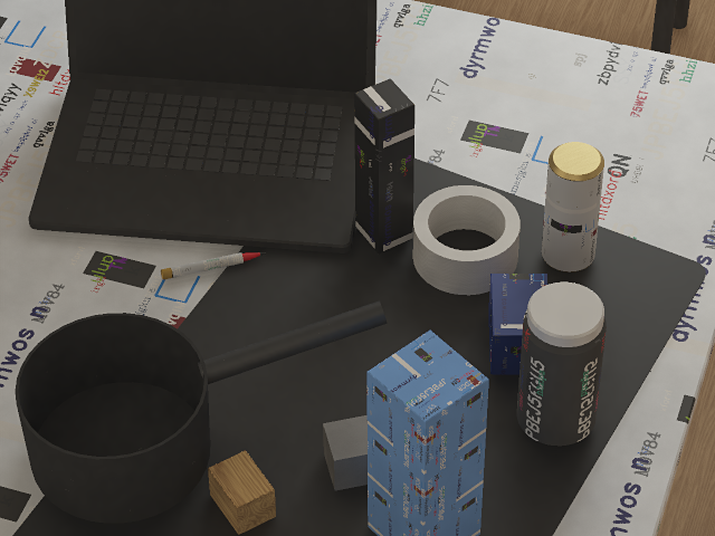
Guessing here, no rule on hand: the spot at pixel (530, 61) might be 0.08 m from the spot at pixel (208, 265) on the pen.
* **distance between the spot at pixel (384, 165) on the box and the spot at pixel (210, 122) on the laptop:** 0.27 m
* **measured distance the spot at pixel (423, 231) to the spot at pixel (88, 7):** 0.45 m
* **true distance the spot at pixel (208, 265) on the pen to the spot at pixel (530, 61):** 0.46 m
